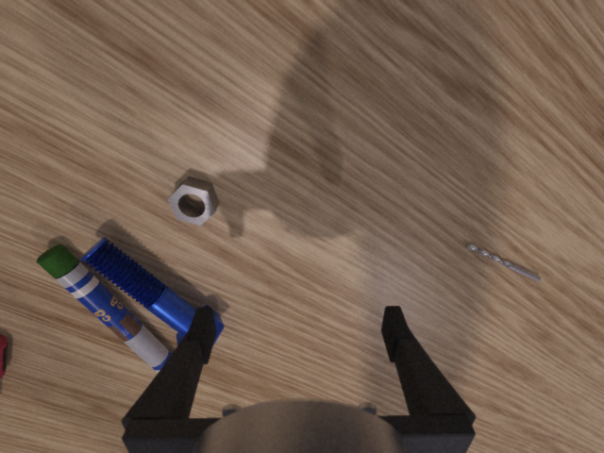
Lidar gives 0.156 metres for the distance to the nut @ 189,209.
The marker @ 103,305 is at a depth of 0.179 metres.
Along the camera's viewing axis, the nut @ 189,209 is 0.156 metres out.
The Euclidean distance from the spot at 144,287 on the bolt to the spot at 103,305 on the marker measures 0.035 metres.
